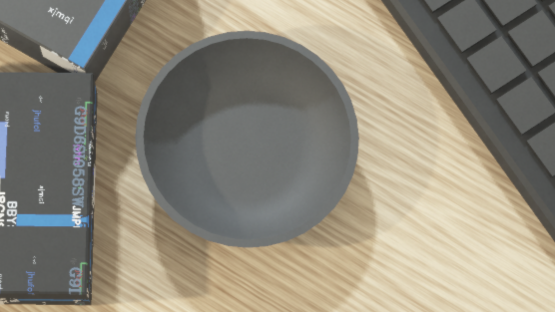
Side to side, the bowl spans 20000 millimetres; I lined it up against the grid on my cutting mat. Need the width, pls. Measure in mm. It looks closer to 82 millimetres, so I'd double-check that 20000 millimetres.
